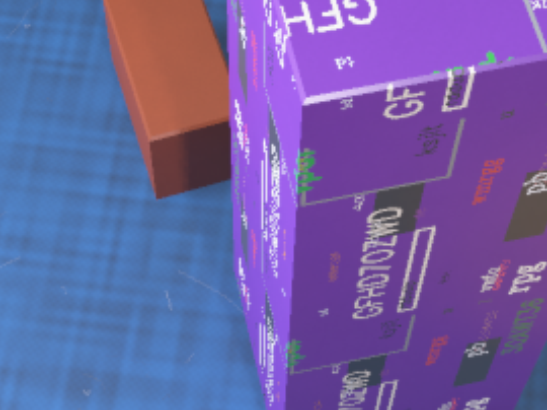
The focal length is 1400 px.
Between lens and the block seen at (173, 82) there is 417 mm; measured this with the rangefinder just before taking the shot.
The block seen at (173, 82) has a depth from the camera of 417 mm.
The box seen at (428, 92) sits 232 mm from the camera.
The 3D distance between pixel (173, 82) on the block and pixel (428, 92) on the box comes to 194 mm.
